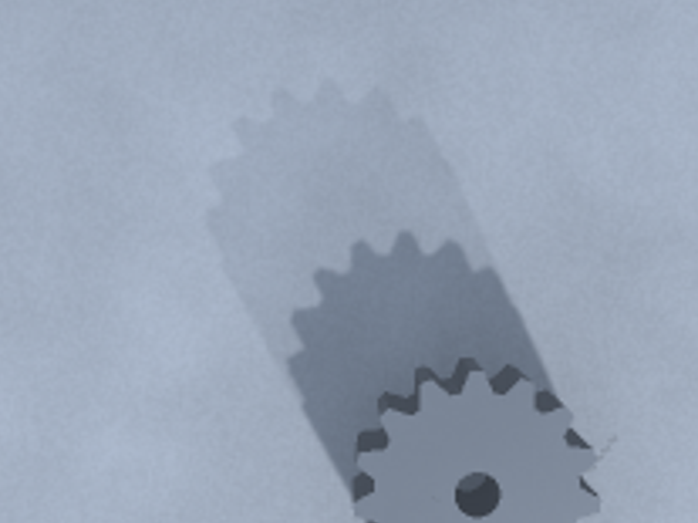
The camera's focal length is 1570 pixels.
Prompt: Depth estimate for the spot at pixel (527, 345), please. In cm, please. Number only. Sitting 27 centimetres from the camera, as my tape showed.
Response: 27

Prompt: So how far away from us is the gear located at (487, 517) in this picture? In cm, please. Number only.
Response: 24.5

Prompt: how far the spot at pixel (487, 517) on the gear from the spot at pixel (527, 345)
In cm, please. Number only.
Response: 3.7

